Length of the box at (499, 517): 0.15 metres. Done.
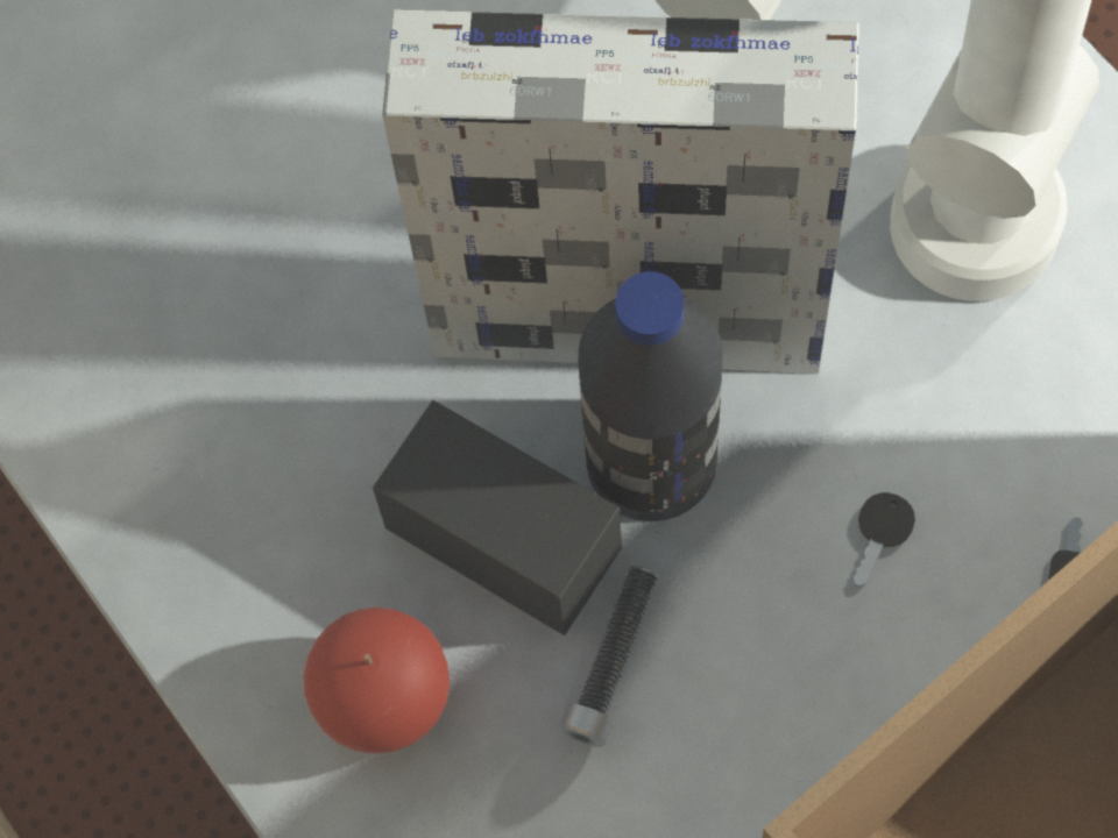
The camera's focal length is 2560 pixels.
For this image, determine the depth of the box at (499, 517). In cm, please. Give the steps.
Actual size = 15.0 cm, as given
Opposite edges: (395, 454), (602, 577)
Apparent size = sqrt((602 - 395)^2 + (577 - 454)^2) = 241 px
Distance = focal length * actual size / apparent size = 2560 * 15.0 / 241 = 159.3 cm
